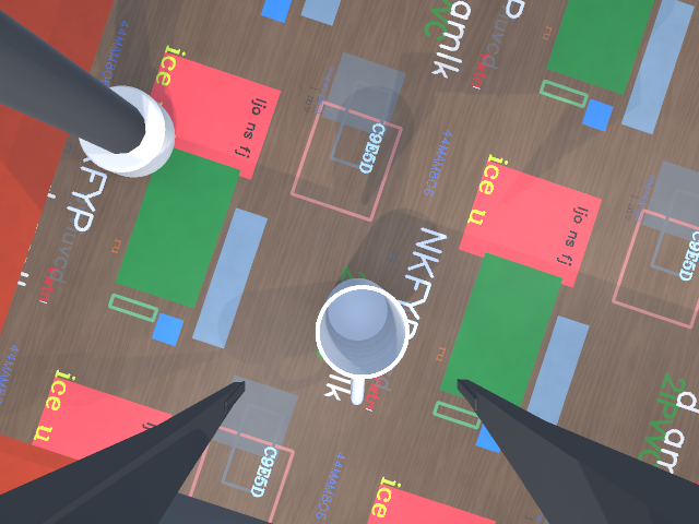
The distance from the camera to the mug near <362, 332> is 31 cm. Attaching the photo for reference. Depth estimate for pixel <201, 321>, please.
31.3 cm.
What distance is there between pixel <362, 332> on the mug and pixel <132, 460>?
24.8 cm.
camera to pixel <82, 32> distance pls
95.3 cm.
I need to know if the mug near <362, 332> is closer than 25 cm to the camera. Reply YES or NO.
NO.
